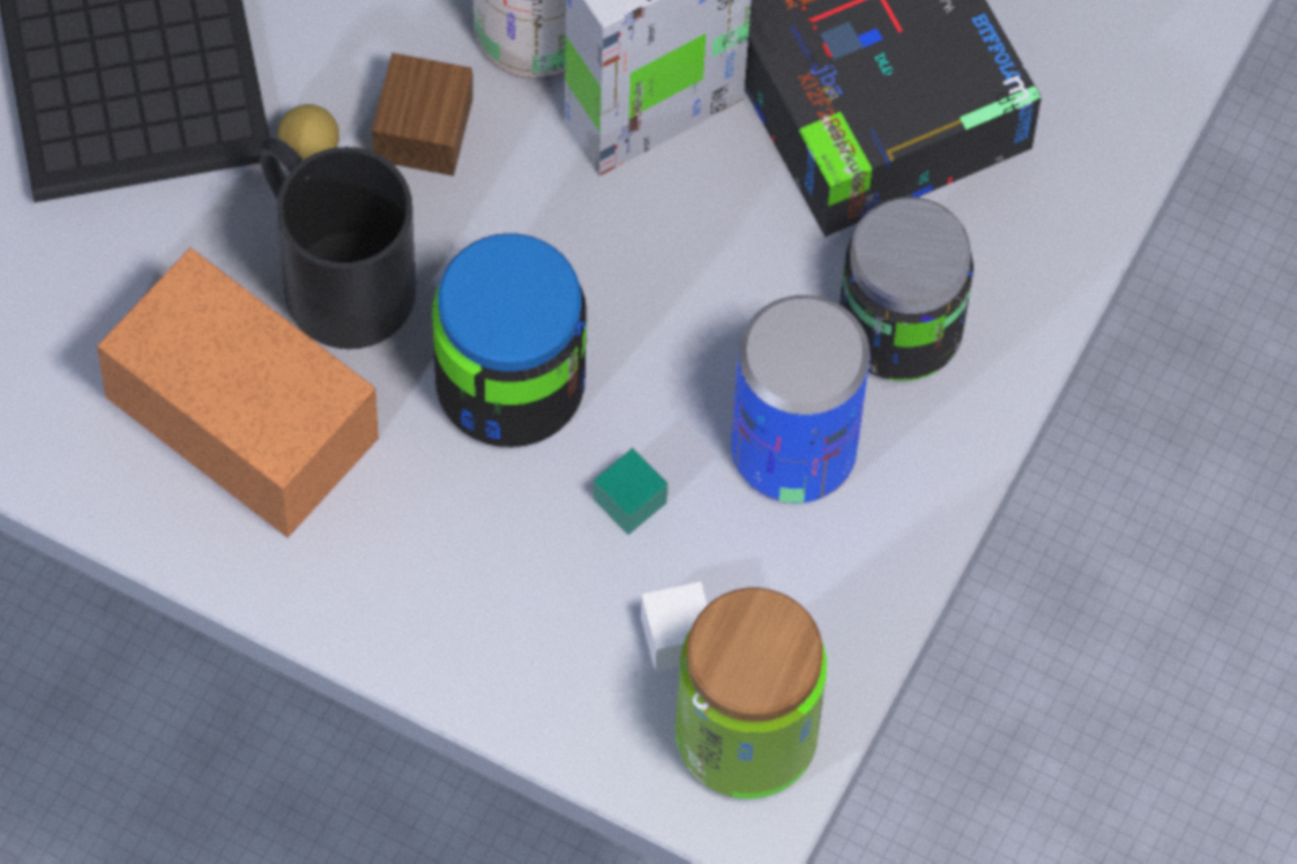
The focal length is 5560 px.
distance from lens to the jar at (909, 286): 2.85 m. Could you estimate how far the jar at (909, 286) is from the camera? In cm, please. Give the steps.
Distance ≈ 285.0 cm, as given
There's nothing to calculate: the depth is 285.0 cm.
